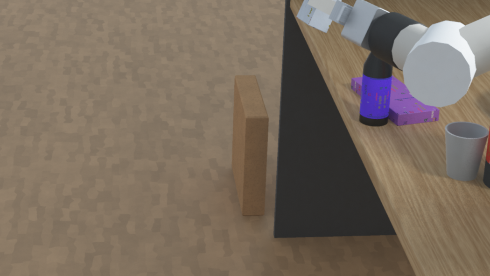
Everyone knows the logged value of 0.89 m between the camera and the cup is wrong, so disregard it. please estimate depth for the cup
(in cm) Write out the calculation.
Actual size ≈ 6.0 cm
Edge pixels: (445, 151), (483, 151)
Size in pixels = 483 - 445 = 38 px
Focal length ≈ 1120 px
Distance = focal length × actual size / size in pixels = 1120 × 6.0 / 38 = 176.8 cm
